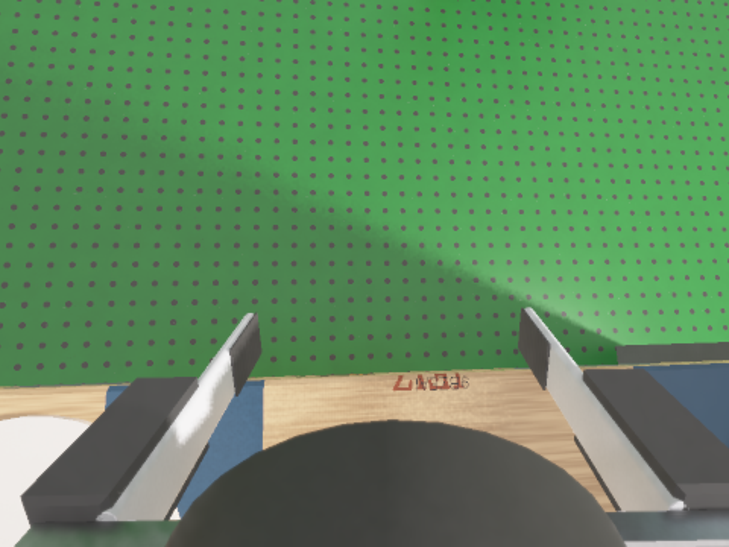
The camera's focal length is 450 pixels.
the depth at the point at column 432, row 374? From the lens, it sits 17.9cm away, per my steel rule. 17.9cm
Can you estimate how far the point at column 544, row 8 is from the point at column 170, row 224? 108.4cm
